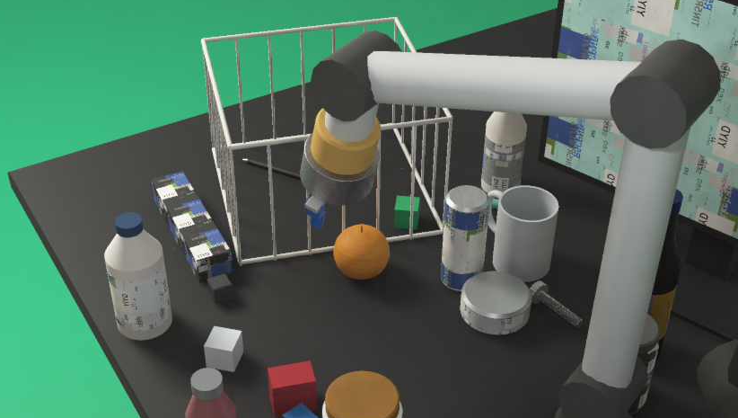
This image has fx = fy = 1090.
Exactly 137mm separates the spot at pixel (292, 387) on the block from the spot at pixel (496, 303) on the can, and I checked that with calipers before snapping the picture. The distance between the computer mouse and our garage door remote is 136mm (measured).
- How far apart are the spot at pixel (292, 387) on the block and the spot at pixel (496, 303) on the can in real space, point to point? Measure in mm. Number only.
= 137
